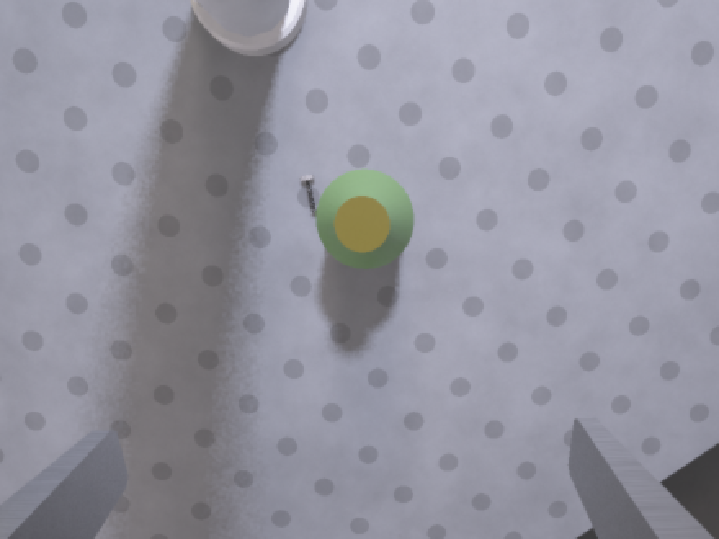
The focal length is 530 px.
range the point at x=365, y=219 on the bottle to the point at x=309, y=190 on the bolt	183 millimetres
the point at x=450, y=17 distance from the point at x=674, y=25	186 millimetres
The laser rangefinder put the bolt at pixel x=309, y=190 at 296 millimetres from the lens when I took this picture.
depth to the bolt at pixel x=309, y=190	296 millimetres
